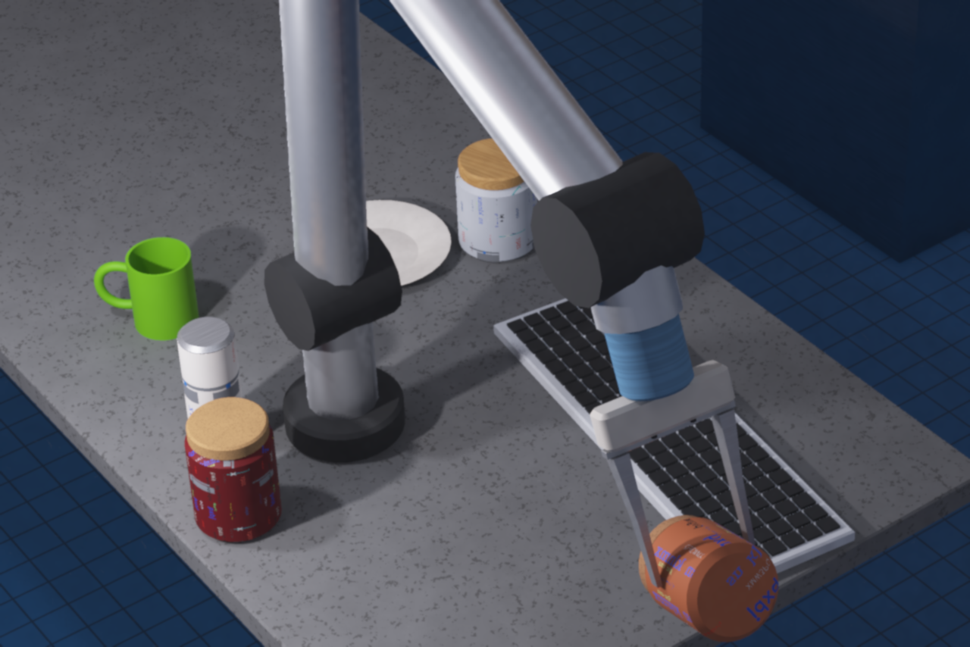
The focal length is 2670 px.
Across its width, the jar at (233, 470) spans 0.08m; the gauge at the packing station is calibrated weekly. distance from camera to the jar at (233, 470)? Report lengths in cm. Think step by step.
Physical size = 8.0 cm (your figure)
Edges: (188, 474), (276, 464)
Size in pixels = √((276 - 188)² + (474 - 464)²) = 89 px
Depth = focal length × physical size / size in pixels = 2670 × 8.0 / 89 = 240.0 cm
